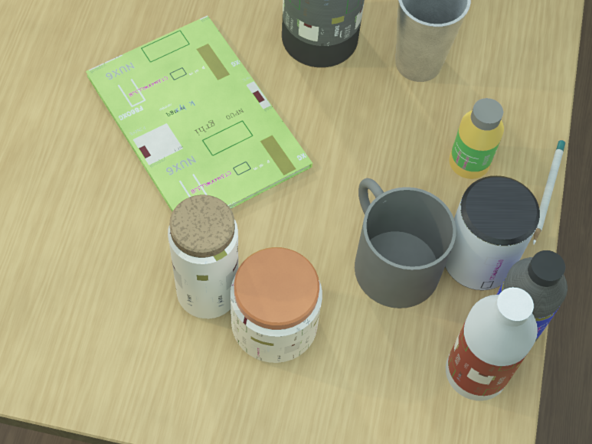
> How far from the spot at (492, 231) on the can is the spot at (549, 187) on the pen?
173 mm
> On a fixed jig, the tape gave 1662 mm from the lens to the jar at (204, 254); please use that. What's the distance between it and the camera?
1662 mm
